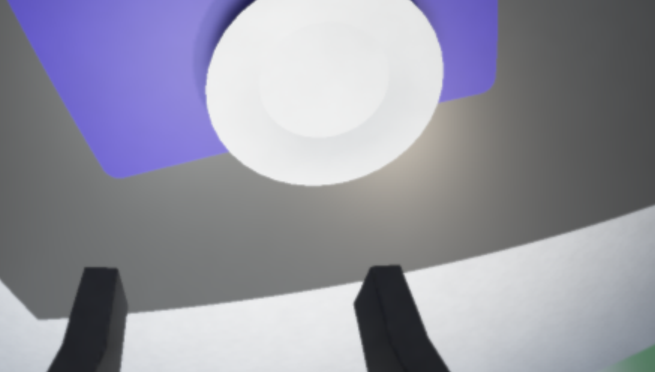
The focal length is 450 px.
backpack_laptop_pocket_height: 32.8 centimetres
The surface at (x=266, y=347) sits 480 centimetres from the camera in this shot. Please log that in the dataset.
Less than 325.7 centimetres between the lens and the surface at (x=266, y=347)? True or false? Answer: False.
